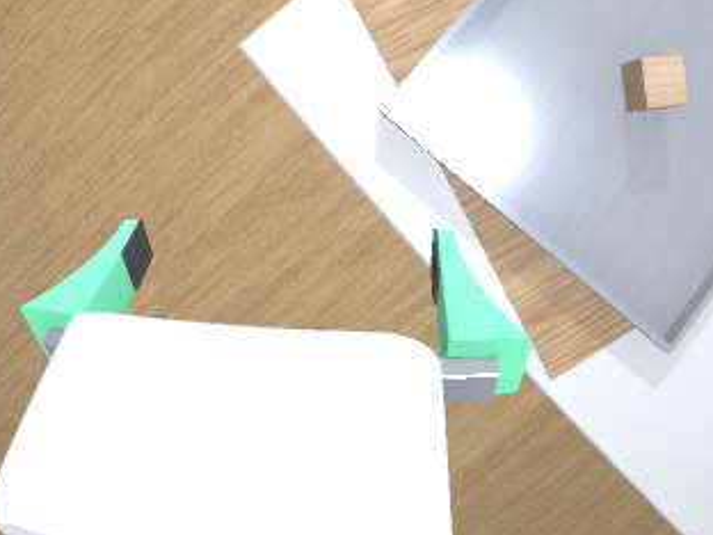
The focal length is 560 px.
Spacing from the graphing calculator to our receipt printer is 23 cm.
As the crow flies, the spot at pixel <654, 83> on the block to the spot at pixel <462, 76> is 12 cm.
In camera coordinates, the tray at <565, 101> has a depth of 33 cm.
